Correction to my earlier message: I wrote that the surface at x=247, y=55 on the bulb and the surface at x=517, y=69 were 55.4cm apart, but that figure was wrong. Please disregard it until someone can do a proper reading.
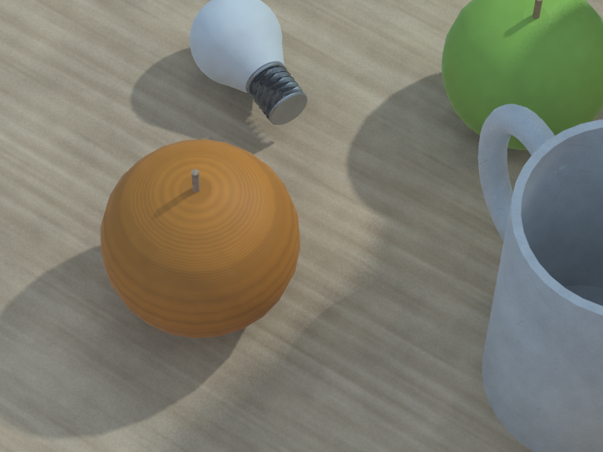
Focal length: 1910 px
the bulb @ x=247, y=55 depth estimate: 69.9cm
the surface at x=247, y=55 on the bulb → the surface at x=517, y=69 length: 10.1cm
